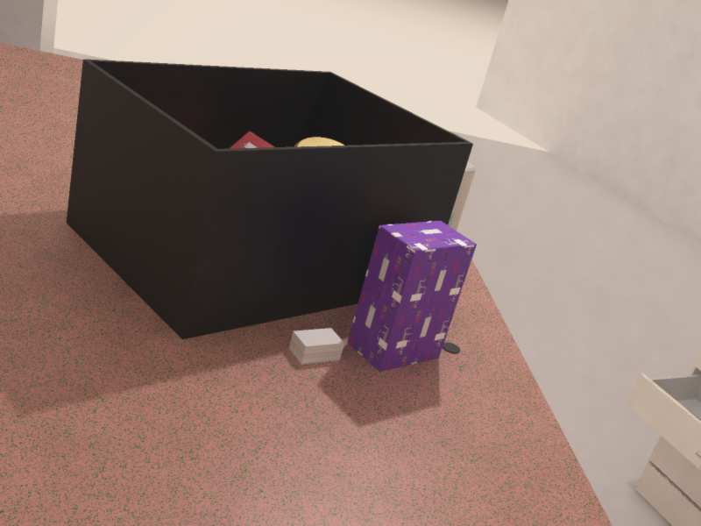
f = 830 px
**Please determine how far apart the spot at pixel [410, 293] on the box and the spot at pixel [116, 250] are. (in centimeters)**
36.1

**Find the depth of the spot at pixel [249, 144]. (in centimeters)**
114.7

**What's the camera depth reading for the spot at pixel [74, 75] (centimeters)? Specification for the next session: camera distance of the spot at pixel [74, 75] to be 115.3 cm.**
169.9

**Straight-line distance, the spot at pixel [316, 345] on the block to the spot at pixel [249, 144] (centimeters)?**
35.7

